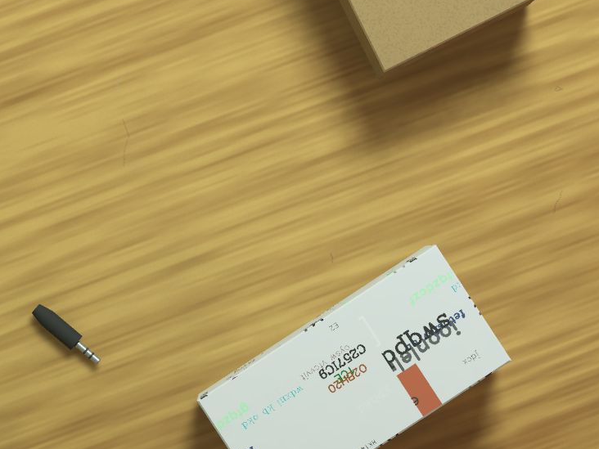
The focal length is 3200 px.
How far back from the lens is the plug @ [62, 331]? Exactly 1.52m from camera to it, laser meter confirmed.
1.52m.
